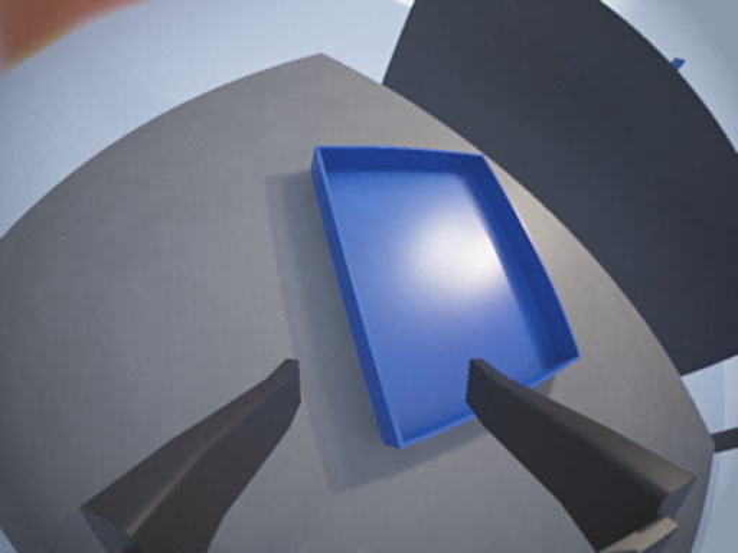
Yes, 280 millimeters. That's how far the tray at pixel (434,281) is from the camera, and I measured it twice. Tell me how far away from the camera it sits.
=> 280 millimeters
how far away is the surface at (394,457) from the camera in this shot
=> 204 millimeters
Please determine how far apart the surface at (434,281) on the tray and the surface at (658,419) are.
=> 467 millimeters
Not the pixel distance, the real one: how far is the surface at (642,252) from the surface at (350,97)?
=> 744 millimeters
